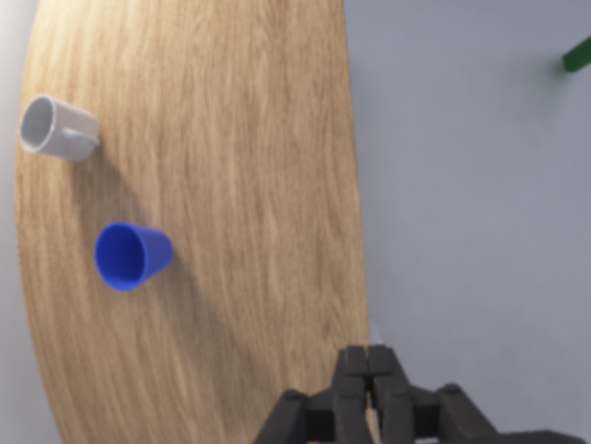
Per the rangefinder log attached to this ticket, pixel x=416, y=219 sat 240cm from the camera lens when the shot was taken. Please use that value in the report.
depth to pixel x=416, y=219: 240cm
